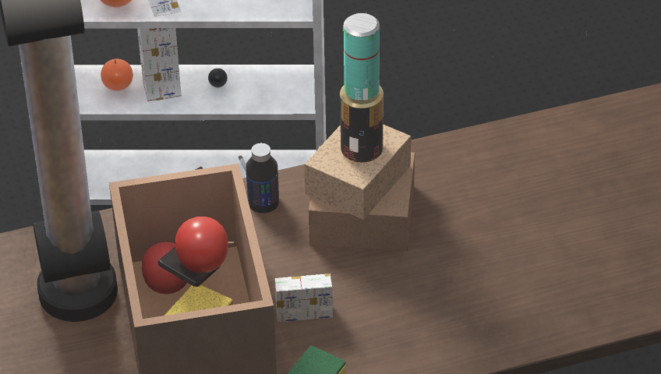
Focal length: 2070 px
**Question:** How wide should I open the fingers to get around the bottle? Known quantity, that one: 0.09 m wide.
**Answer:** 0.09 m

